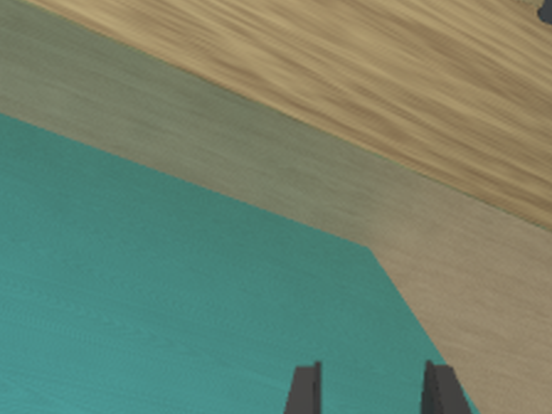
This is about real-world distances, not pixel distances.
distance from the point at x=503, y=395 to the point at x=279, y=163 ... 0.839 metres
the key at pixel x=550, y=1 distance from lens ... 0.303 metres
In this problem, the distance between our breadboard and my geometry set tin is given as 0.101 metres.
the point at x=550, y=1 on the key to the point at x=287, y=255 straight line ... 0.697 metres
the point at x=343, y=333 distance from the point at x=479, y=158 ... 0.496 metres
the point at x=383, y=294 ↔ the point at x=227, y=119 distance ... 0.409 metres
